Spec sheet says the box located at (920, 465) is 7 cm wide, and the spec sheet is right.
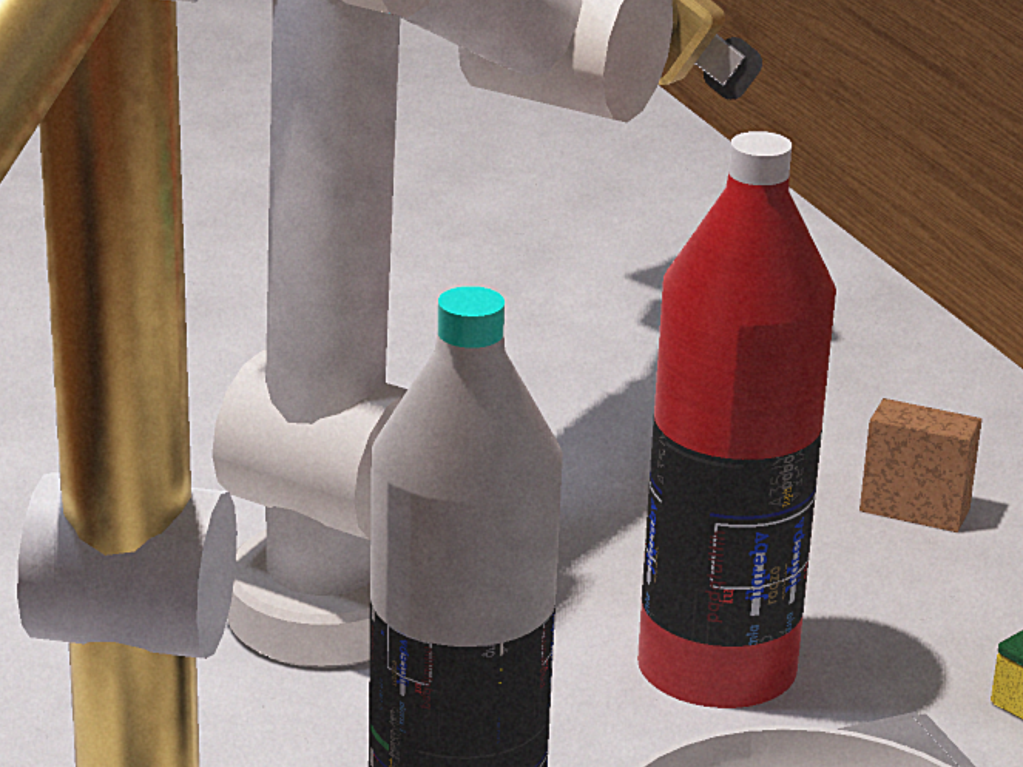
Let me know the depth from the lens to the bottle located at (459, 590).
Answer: The camera is 143 cm from the bottle located at (459, 590).
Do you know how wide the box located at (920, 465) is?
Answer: 7 cm
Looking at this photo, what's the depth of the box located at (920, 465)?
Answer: That's 185 cm.
